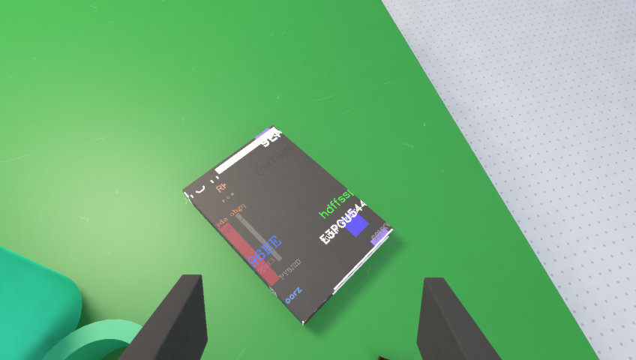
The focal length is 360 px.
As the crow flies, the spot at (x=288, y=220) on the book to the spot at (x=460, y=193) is 20 centimeters.
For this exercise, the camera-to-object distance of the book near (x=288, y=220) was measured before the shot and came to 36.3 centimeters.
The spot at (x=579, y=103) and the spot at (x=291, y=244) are 164.4 centimeters apart.
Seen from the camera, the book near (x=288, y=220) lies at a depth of 36.3 centimeters.
